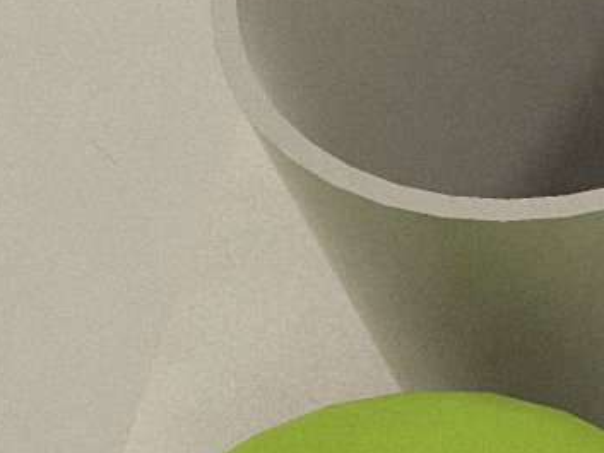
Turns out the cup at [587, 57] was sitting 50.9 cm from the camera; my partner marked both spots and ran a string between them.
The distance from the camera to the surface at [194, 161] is 160.2 cm.
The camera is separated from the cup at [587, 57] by 50.9 cm.
